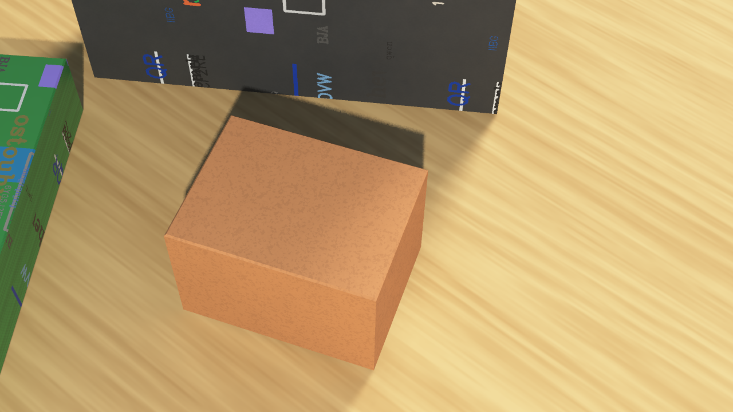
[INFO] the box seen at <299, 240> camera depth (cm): 40.6
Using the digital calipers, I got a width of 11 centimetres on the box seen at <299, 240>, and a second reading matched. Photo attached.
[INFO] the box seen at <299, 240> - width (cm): 11
